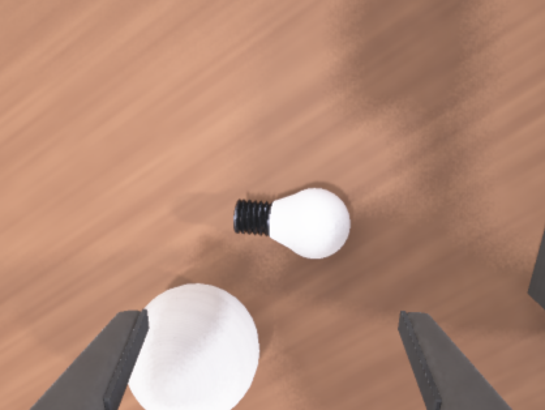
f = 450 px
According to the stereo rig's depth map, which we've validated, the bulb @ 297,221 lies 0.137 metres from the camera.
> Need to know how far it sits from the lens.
0.137 metres.
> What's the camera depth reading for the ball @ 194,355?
About 0.13 metres.
